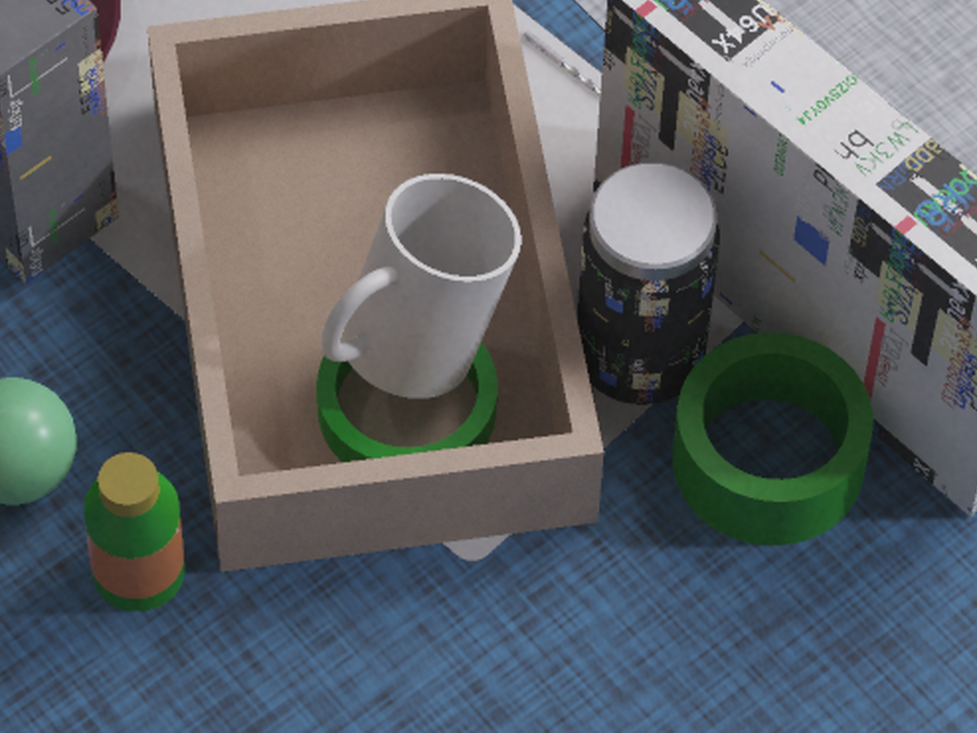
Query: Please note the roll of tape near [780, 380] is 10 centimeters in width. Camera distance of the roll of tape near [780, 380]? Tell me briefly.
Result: 218 centimeters from the camera.
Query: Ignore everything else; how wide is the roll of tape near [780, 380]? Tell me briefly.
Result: 10 centimeters, going by the figure you gave.
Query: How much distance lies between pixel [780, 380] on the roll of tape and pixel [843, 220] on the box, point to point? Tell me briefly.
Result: It comes to 14 centimeters.
